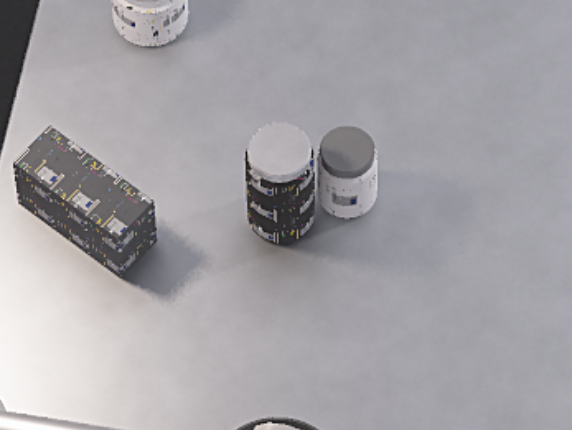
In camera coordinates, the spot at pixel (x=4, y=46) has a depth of 6.3 metres.
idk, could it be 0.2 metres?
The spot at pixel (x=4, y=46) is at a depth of 6.3 metres.
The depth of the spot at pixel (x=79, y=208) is 5 metres.
